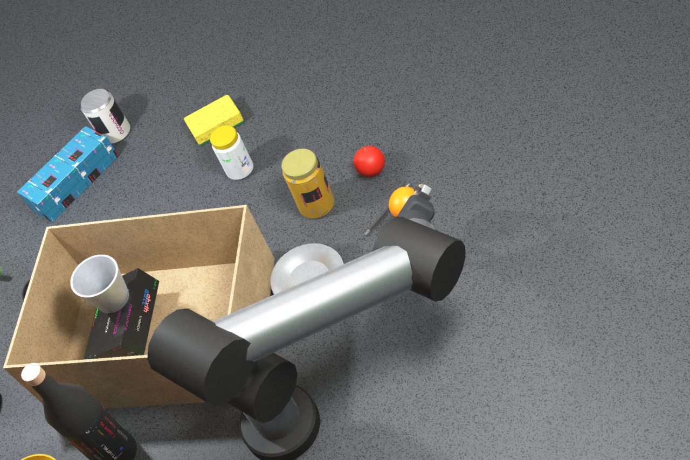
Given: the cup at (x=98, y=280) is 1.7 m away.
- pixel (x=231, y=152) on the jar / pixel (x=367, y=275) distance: 0.6 m
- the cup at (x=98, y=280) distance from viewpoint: 1.7 m
